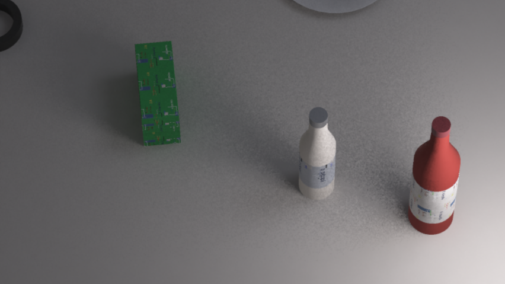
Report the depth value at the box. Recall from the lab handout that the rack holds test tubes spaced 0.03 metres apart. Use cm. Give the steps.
True size ≈ 6.3 cm
Opposite edges: (139, 95), (176, 91)
Size in the image = √((176 − 139)² + (95 − 91)²) = 37 px
Focal length ≈ 2340 px
Distance from the camera = focal length × true size ÷ size in the image = 2340 × 6.3 ÷ 37 = 398.4 cm
